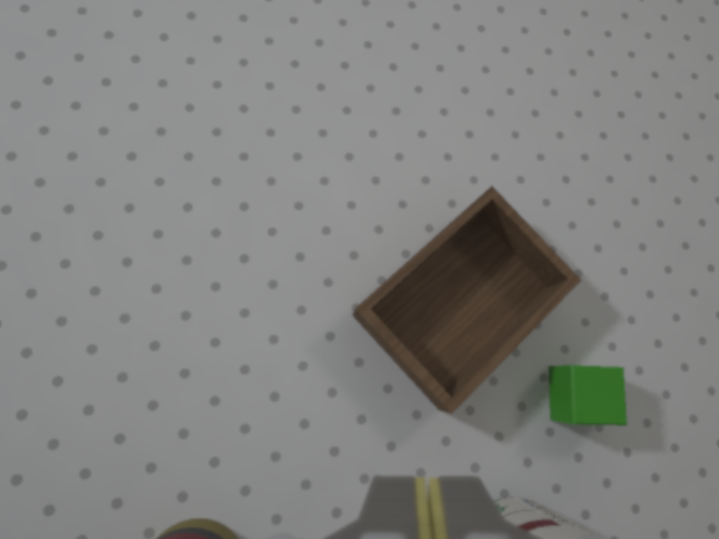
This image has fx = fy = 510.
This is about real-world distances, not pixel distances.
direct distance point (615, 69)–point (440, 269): 17 cm
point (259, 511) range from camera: 24 cm
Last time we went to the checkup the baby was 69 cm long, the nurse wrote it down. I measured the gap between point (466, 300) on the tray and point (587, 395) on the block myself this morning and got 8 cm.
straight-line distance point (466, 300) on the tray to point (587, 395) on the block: 8 cm
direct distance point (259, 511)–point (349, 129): 21 cm
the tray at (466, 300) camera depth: 29 cm
